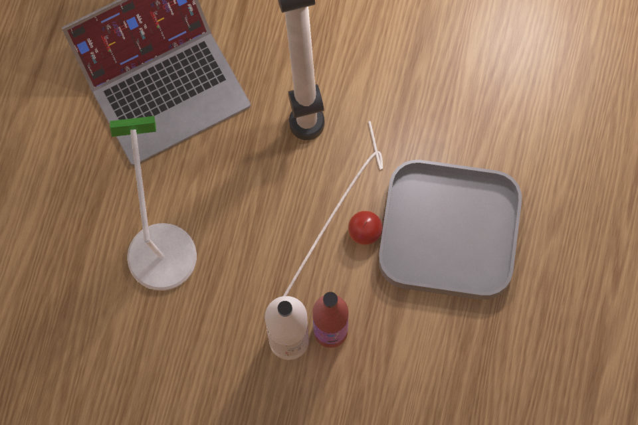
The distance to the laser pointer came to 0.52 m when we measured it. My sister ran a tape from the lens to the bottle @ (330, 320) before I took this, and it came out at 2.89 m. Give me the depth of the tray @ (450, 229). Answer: That's 3.13 m.
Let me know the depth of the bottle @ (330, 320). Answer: You said it's 2.89 m.
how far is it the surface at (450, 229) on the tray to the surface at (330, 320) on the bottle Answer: It comes to 0.38 m.
